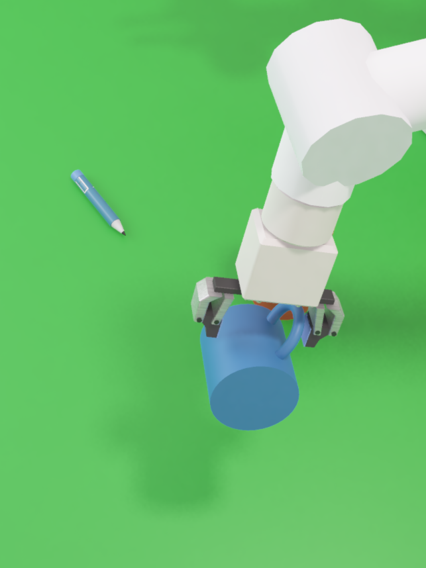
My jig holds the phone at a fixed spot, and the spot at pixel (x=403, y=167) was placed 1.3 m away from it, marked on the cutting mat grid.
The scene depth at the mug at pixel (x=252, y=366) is 0.84 m.
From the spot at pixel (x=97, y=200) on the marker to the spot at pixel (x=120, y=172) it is 0.061 m.
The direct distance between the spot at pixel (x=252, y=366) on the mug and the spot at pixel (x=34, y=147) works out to 0.56 m.
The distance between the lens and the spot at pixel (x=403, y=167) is 1.3 m.
